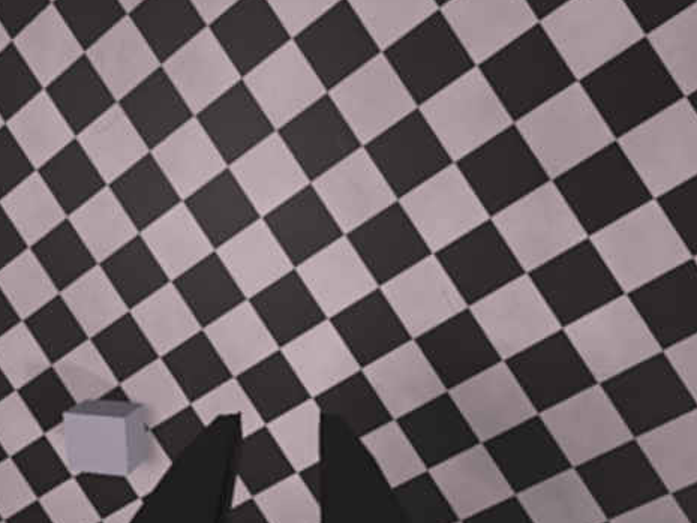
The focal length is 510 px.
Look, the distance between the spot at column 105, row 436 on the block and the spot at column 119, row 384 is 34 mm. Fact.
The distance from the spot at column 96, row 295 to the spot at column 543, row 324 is 271 mm.
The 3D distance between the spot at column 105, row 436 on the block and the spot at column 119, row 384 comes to 34 mm.
